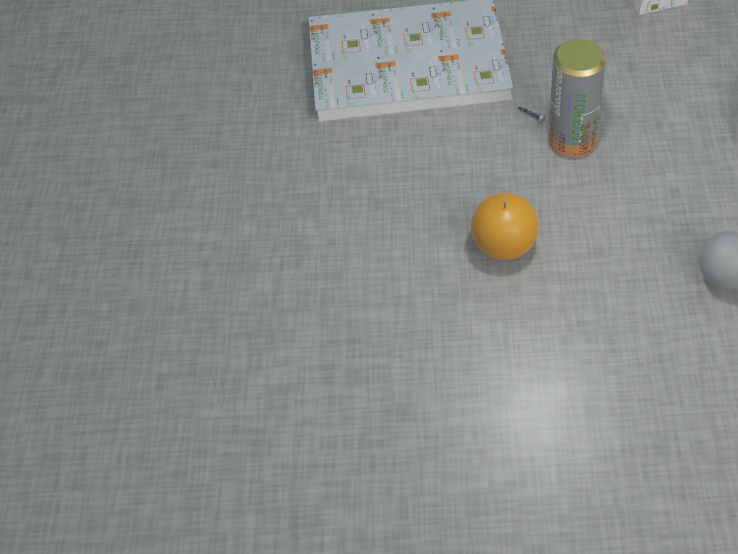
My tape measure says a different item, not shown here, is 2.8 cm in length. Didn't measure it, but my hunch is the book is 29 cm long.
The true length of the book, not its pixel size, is 21.8 cm.
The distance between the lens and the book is 128.3 cm.
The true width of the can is 5.1 cm.
